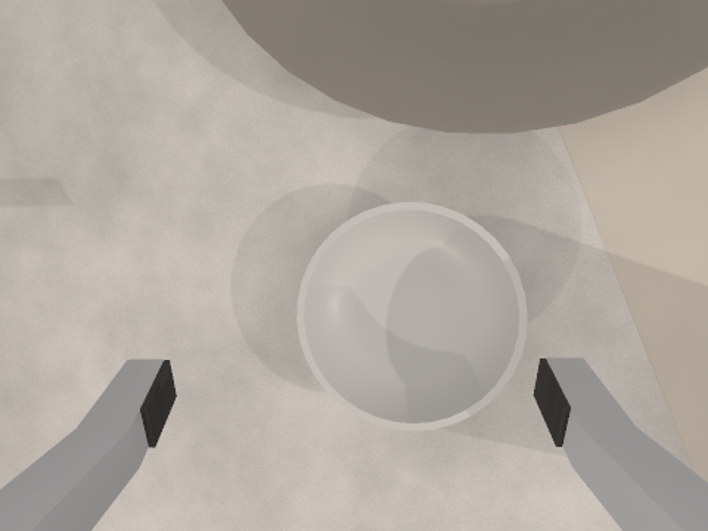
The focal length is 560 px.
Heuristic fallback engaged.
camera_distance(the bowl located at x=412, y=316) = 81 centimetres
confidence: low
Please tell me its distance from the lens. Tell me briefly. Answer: I'd estimate 23.1 centimetres.
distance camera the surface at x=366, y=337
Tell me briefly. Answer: Depth: 23.5 centimetres.
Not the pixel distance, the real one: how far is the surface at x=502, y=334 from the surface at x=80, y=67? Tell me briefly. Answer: Estimated: 22.3 centimetres.
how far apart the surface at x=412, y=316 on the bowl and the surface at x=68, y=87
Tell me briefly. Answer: About 19.1 centimetres.
